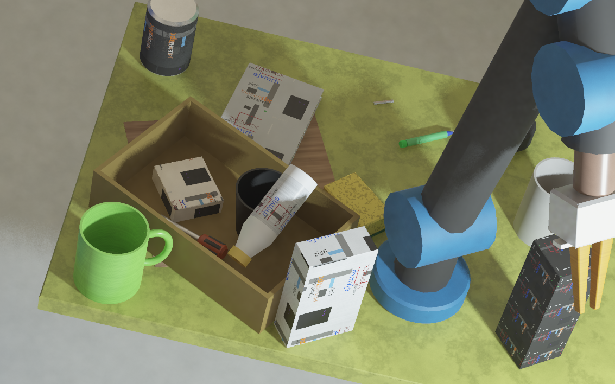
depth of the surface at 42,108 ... 3.61 m
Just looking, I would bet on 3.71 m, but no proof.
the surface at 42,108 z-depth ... 3.61 m
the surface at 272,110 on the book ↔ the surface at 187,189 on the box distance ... 0.22 m
